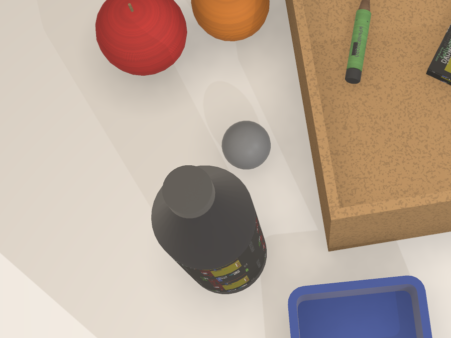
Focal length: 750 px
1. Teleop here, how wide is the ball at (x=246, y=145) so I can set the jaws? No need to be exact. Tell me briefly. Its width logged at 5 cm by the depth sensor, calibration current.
The answer is 5 cm.
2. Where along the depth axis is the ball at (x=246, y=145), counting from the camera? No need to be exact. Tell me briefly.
Depth: 77 cm.
